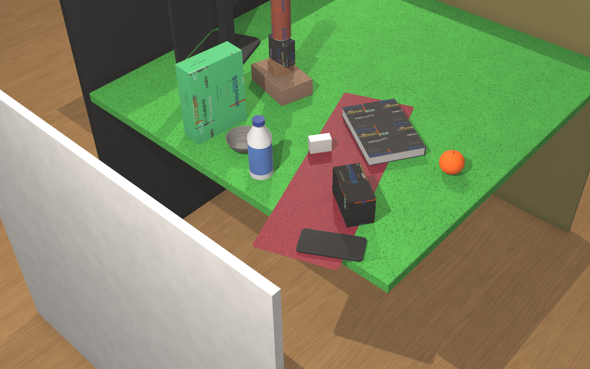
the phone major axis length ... 0.15 meters
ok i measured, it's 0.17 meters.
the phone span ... 0.17 meters
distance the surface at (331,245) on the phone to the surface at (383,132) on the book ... 0.48 meters
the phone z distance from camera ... 1.87 meters
